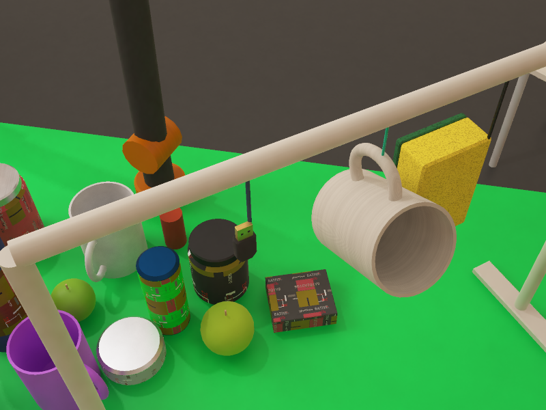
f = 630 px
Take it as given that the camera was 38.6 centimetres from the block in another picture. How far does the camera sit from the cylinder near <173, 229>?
91 centimetres.
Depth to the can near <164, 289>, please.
76.5 centimetres.
